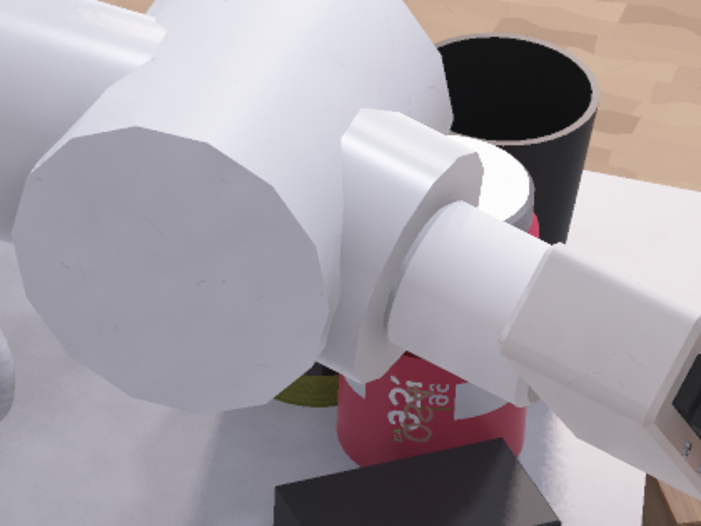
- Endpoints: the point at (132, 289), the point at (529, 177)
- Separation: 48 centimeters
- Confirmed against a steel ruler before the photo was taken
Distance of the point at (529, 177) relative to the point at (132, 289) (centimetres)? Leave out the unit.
48
